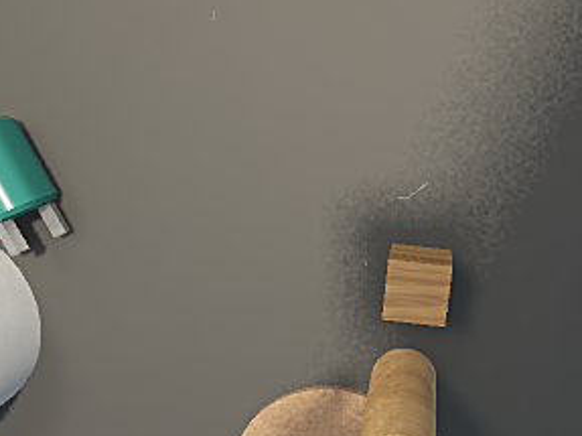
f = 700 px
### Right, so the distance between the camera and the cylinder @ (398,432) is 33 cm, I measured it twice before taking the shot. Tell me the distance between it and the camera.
33 cm.

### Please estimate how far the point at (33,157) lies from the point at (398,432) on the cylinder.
26.2 cm.

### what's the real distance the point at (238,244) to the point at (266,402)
10.7 cm.

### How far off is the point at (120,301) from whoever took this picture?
46.3 cm.

